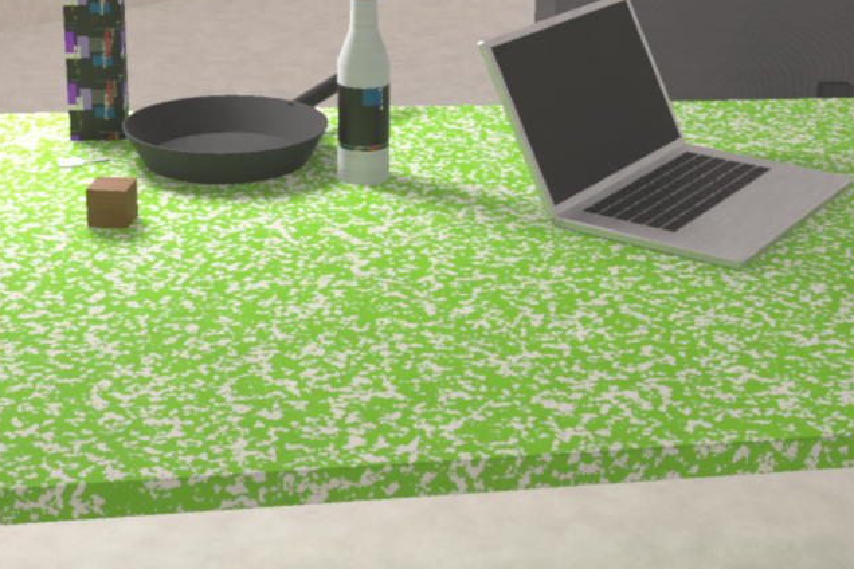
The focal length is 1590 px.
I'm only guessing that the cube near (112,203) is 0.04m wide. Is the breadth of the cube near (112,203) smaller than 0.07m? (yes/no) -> Yes
